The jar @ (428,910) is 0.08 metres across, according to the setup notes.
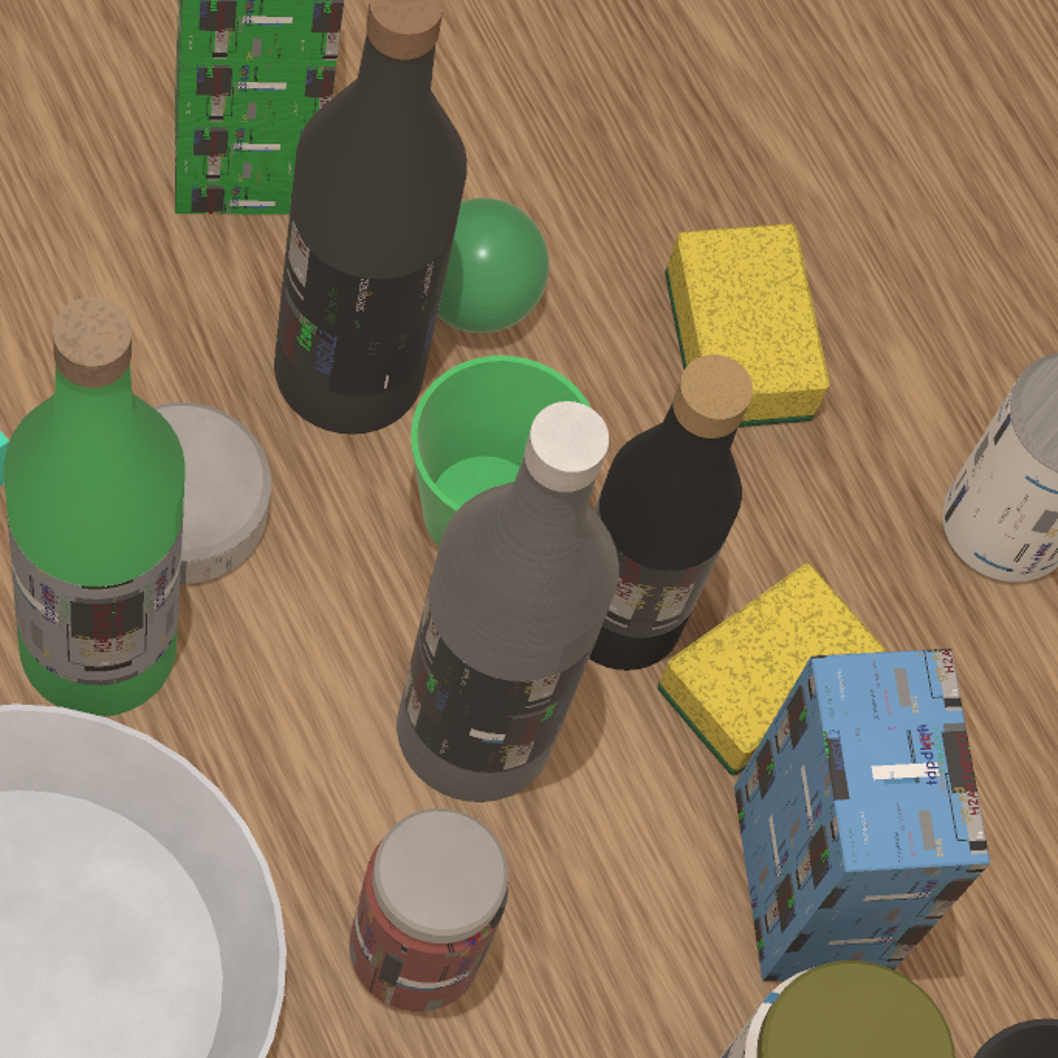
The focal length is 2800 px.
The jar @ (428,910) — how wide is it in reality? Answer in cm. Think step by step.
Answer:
Real size = 8.0 cm (from the question)
So the width is 8.0 cm.
